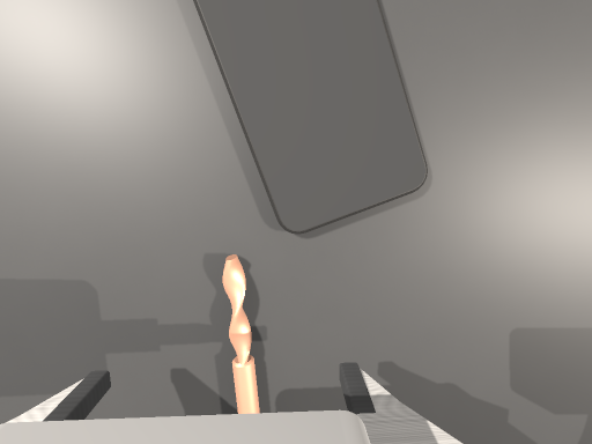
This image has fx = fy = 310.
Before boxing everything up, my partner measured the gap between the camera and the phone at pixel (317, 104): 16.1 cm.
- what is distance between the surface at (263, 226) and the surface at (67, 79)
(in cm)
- 12.7 cm.
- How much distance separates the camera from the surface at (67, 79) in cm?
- 16.1 cm.
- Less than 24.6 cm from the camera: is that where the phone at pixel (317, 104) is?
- Yes.
